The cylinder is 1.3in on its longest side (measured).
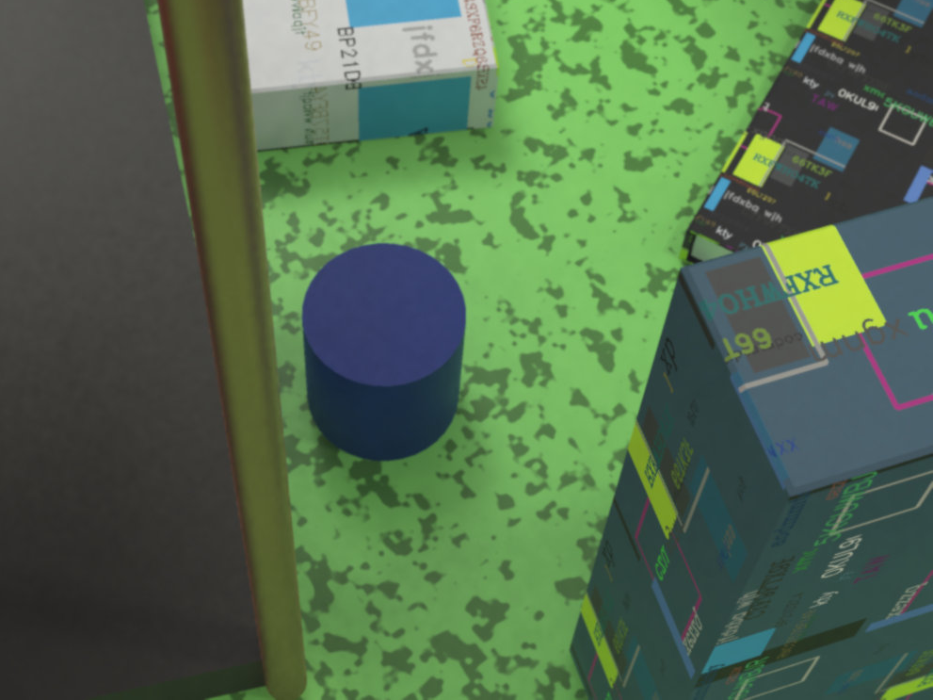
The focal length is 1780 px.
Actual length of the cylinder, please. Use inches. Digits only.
1.3
